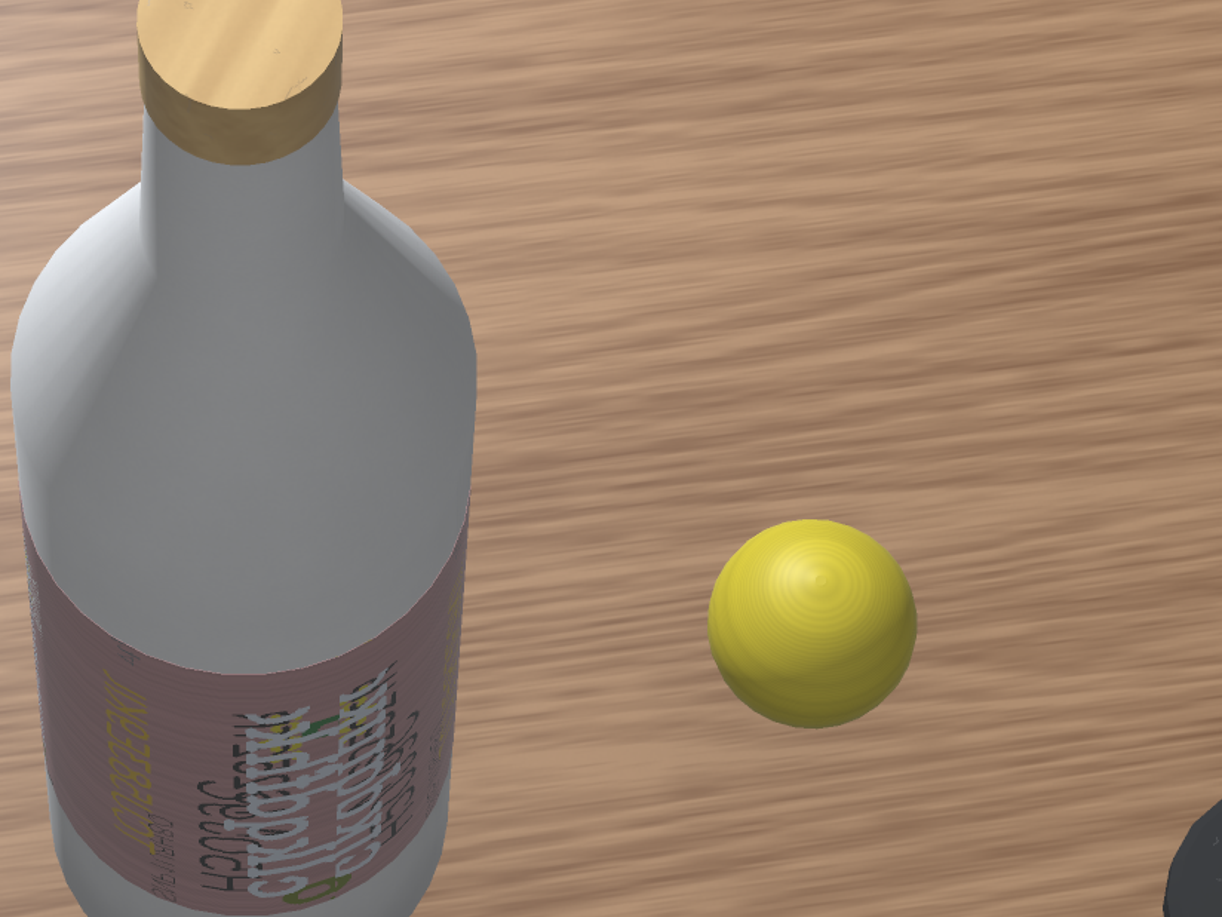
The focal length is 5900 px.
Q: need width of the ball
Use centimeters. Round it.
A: 4
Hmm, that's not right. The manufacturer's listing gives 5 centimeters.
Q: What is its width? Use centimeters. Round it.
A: 5
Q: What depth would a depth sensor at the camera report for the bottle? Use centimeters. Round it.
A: 119
